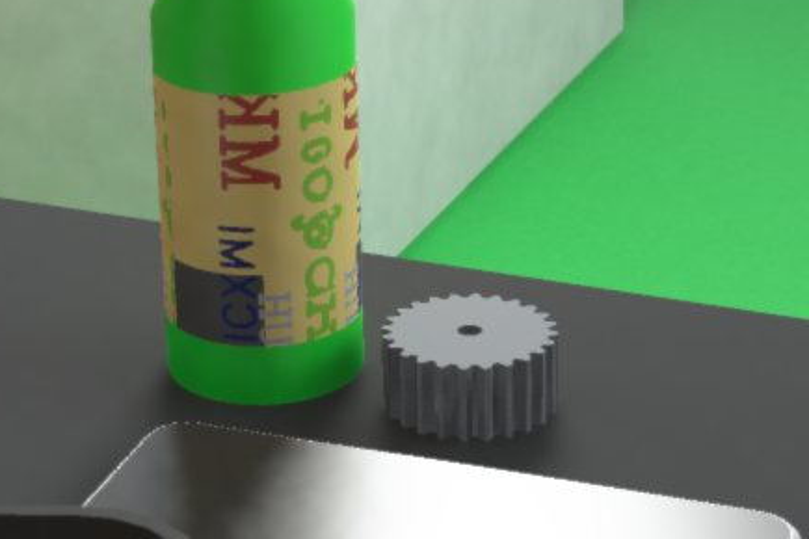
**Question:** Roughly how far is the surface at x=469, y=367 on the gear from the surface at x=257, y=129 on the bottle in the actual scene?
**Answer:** 7.1 centimetres

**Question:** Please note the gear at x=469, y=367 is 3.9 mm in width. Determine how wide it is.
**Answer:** I think there's been a mix-up: it looks like 3.9 centimetres, not 3.9 mm.

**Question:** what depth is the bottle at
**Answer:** 55.7 centimetres

